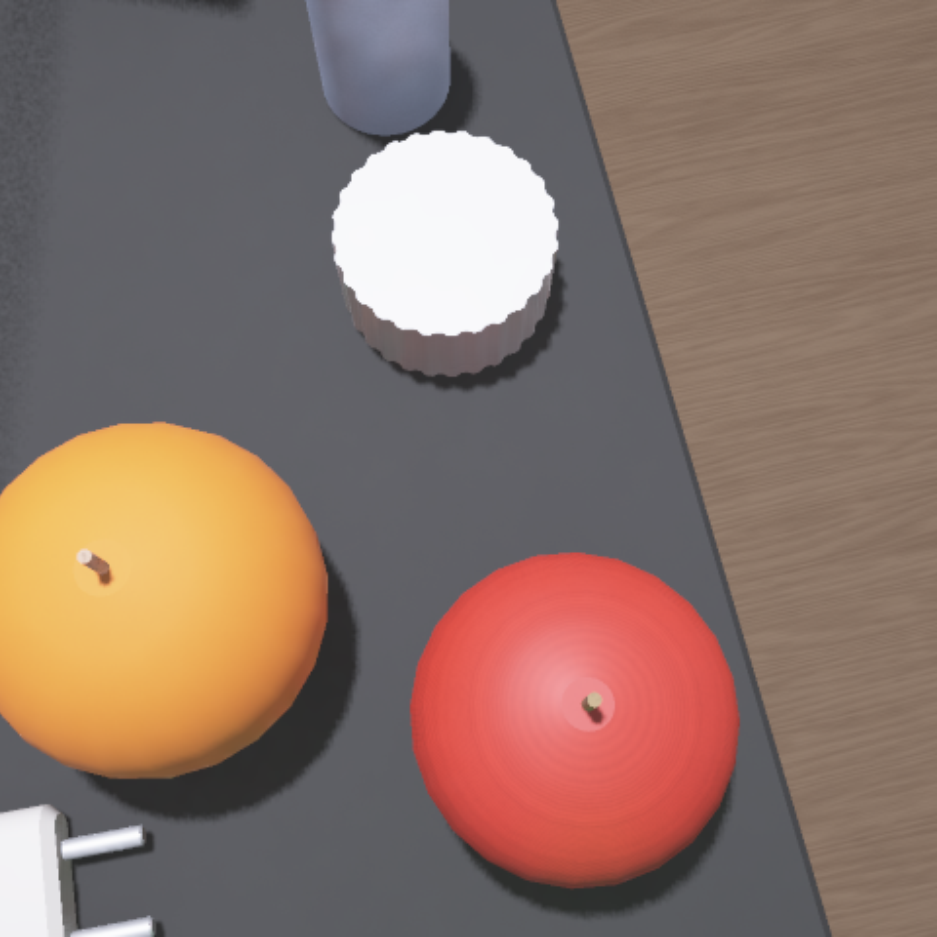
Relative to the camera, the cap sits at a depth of 10.4 inches.
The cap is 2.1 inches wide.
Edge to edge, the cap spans 2.1 inches.
